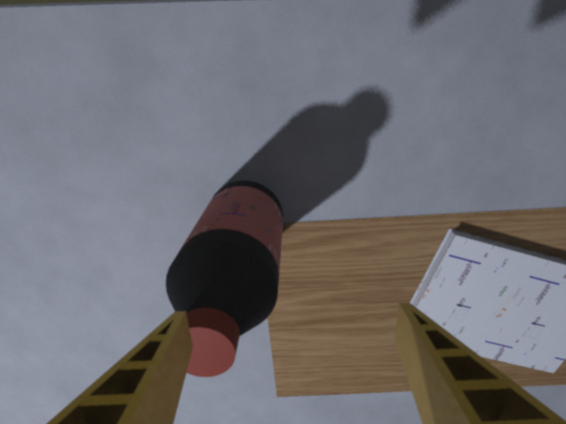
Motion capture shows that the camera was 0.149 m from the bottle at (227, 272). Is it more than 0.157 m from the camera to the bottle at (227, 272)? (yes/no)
No
